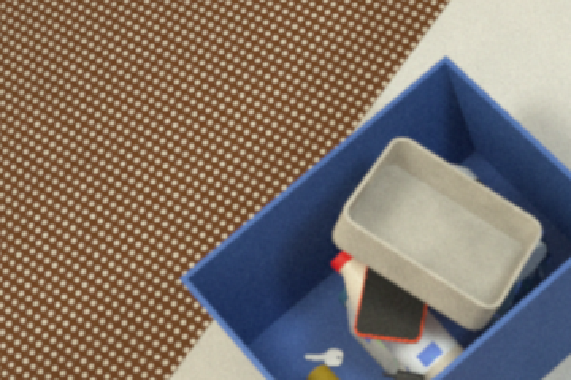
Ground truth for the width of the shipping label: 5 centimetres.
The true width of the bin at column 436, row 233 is 20 centimetres.
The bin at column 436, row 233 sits 157 centimetres from the camera.
